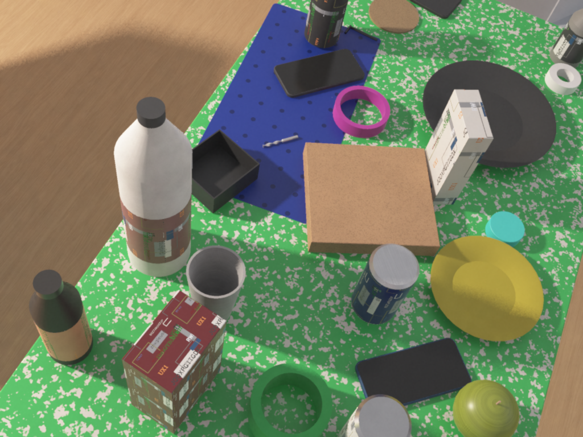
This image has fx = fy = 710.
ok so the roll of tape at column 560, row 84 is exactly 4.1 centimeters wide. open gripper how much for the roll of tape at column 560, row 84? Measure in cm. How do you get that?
Physical size = 4.1 cm, as given
So the width is 4.1 cm.
